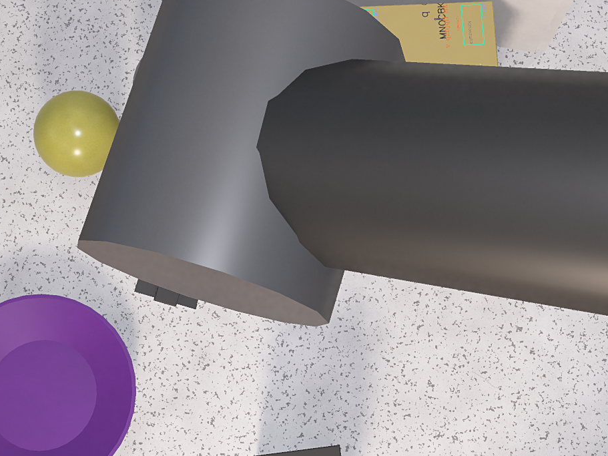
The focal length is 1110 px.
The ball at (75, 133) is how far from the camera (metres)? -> The scene depth at the ball at (75, 133) is 0.818m.
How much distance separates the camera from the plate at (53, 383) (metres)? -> The z-distance from the camera to the plate at (53, 383) is 0.84m.
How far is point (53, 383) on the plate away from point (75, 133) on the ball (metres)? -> Going straight from point (53, 383) on the plate to point (75, 133) on the ball covers 0.19m.
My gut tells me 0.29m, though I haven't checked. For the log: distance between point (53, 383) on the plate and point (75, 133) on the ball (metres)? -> Going straight from point (53, 383) on the plate to point (75, 133) on the ball covers 0.19m.
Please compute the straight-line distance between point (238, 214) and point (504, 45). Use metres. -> The direct distance between point (238, 214) and point (504, 45) works out to 0.539m.
